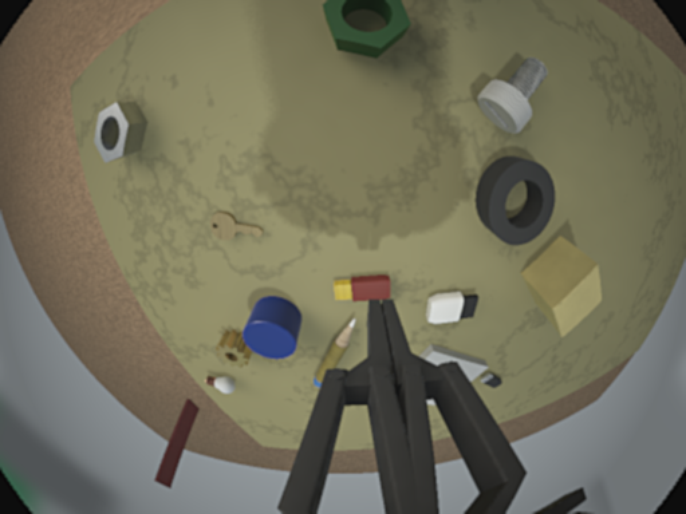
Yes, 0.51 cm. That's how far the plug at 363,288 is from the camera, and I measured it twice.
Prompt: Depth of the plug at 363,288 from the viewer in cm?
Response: About 16.7 cm, going by the photo. Is 0.51 cm a typo?

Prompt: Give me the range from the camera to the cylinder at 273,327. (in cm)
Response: roughly 15.9 cm

